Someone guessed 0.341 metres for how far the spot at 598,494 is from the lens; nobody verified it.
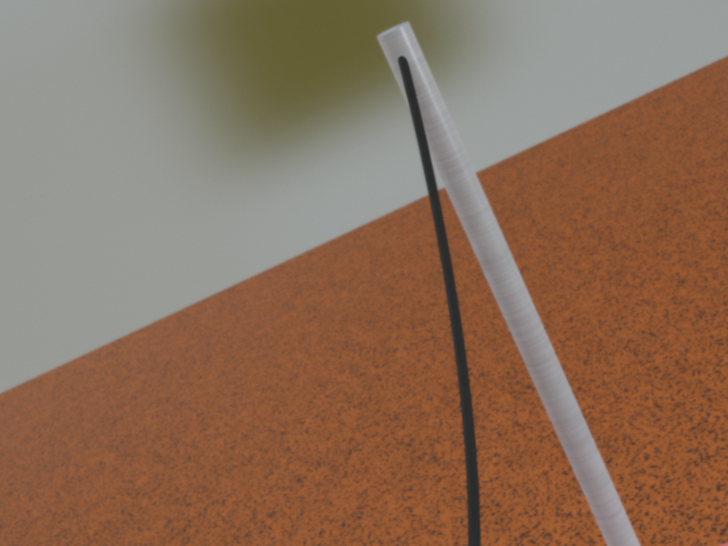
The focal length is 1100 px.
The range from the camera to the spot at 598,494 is 0.616 metres.
